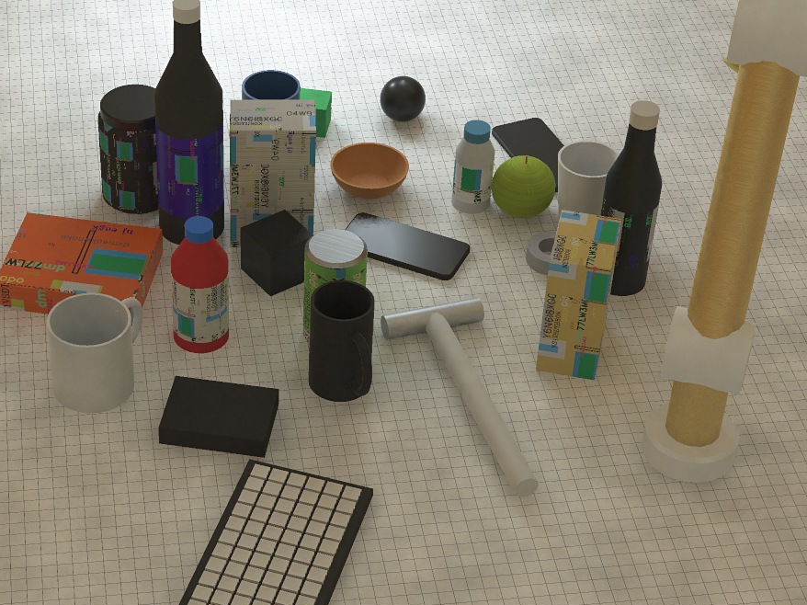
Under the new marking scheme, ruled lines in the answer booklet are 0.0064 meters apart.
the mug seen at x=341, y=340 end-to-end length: 0.13 meters
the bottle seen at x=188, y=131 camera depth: 2.18 meters
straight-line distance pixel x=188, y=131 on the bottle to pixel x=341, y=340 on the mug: 0.32 meters
